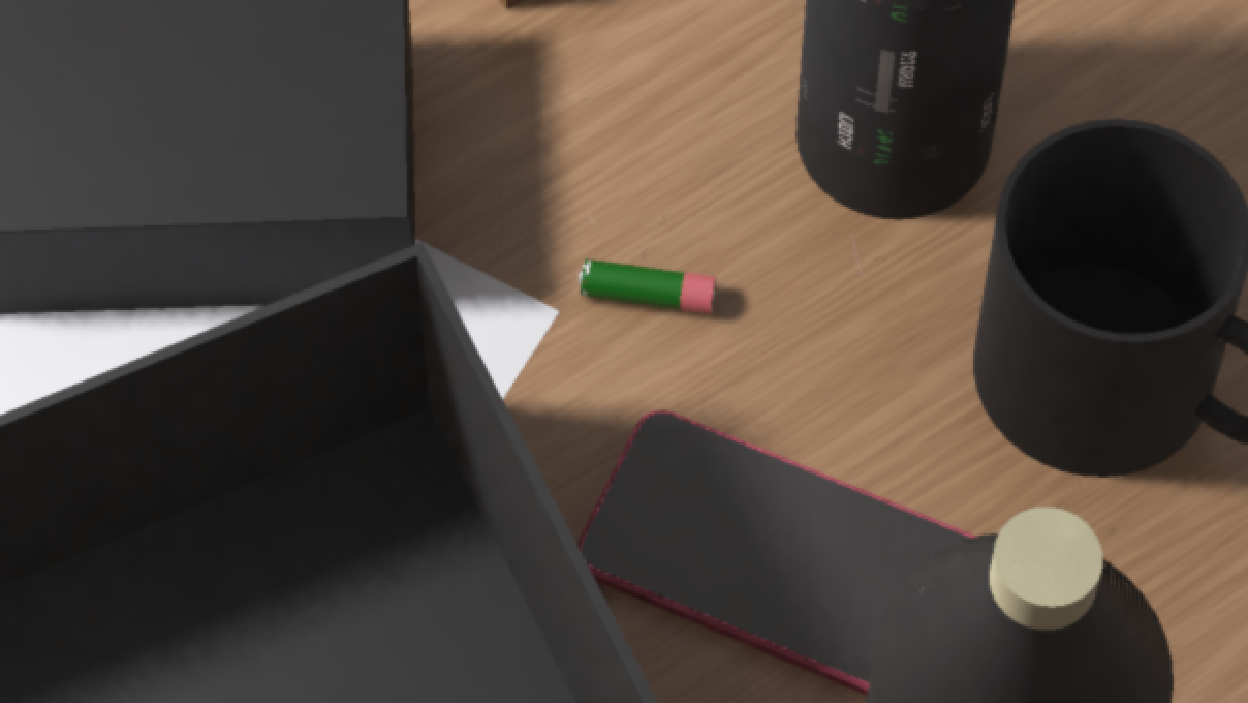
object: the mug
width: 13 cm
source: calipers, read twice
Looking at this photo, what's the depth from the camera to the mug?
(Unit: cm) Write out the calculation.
Real span ≈ 13.0 cm (as stated)
Edge pixels: (978, 324), (1247, 269)
Span in the image = √((1247 - 978)² + (324 - 269)²) = 275 px
Focal length ≈ 3930 px
Distance from the camera = focal length × real span / span in the image = 3930 × 13.0 / 275 = 185.8 cm
